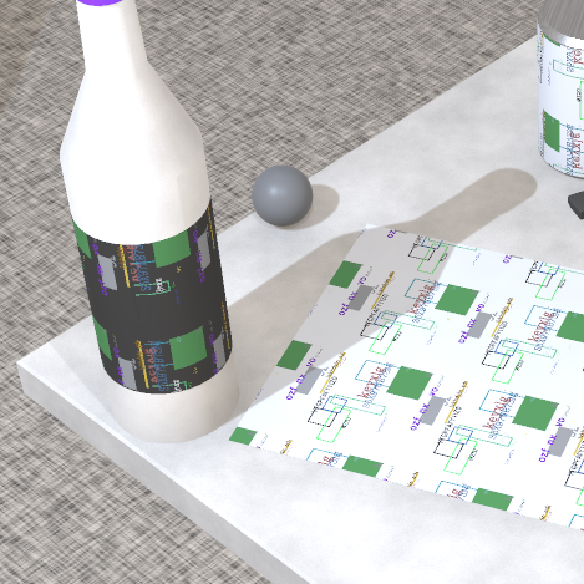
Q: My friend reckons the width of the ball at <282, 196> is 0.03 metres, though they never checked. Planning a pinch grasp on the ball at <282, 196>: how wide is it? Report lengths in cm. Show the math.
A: Distance ≈ 131.2 cm
Edge pixels: (260, 174), (303, 217)
Apparent span = sqrt((303 - 260)^2 + (217 - 174)^2) = 61 px
Focal length ≈ 2050 px
True span = distance * apparent span / focal length = 131.2 * 61 / 2050 = 3.9 cm
